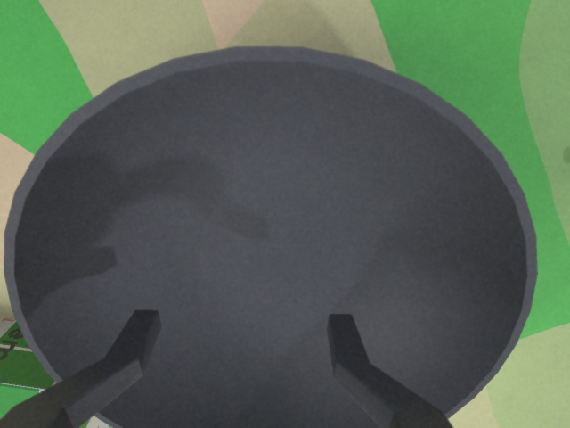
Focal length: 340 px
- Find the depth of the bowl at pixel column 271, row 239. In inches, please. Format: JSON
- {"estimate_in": 5.8}
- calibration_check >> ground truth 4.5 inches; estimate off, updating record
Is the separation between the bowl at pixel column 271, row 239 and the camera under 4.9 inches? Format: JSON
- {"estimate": true}
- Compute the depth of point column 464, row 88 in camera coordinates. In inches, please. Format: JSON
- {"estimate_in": 3.8}
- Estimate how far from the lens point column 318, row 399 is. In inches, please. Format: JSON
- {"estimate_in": 5}
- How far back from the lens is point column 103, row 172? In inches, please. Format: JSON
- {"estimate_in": 3.4}
